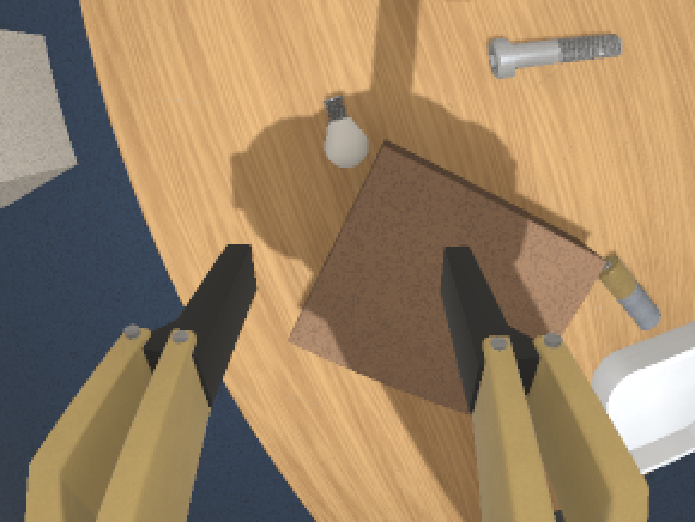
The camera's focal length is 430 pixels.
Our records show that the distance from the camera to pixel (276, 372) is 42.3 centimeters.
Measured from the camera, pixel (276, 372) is 42.3 centimeters away.
